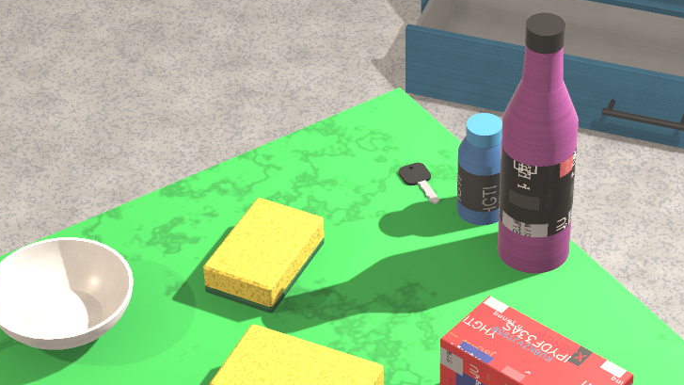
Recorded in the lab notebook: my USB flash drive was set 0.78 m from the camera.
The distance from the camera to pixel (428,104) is 3.3 m.
